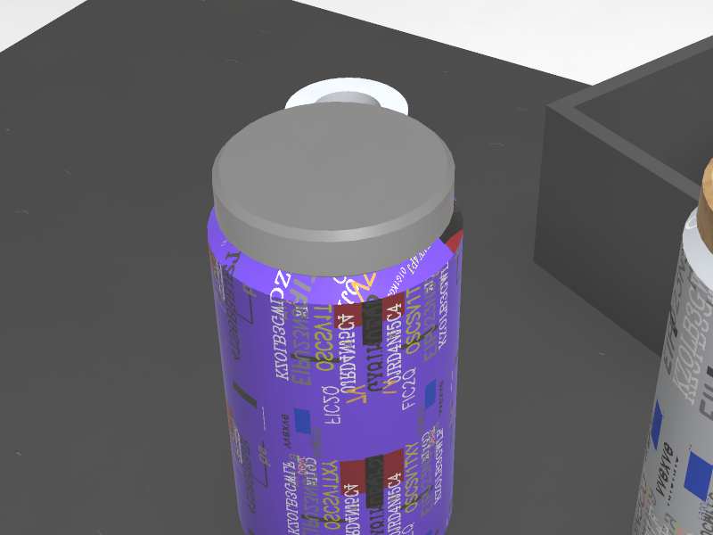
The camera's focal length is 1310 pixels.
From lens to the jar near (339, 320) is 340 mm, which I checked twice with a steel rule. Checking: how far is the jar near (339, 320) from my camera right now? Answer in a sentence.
Seen from the camera, the jar near (339, 320) lies at a depth of 340 mm.
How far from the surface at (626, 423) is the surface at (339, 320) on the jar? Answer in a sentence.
The vector from the surface at (339, 320) on the jar to the surface at (626, 423) has a length of 169 mm.
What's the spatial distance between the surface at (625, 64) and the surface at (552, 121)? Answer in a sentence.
From the surface at (625, 64) to the surface at (552, 121) it is 188 mm.
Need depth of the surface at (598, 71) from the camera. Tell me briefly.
The scene depth at the surface at (598, 71) is 662 mm.
